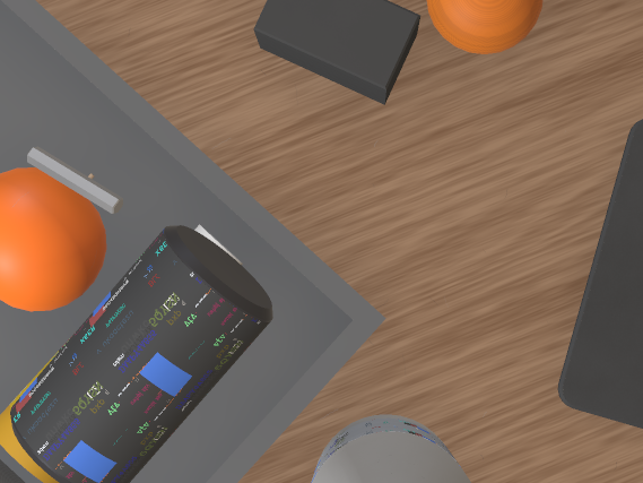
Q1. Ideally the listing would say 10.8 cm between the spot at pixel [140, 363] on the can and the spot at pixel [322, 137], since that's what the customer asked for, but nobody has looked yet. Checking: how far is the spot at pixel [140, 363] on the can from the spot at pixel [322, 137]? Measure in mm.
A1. ~189 mm

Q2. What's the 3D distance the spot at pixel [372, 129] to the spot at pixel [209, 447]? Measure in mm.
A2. ~187 mm

